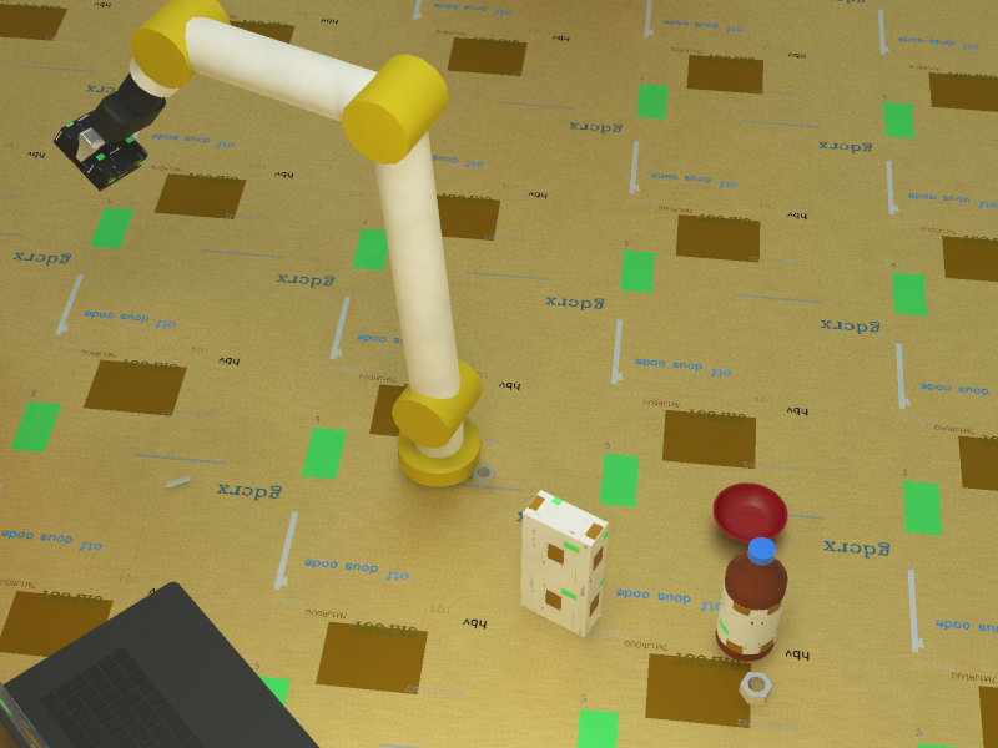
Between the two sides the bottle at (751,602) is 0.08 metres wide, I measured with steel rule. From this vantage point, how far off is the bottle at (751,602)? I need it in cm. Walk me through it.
Actual size ≈ 8.0 cm (given)
Edges: (723, 593), (782, 605)
Apparent size = √((782 − 723)² + (605 − 593)²) = 60 px
Focal length ≈ 1750 px
Depth = focal length × actual size ÷ apparent size = 1750 × 8.0 ÷ 60 = 233.3 cm
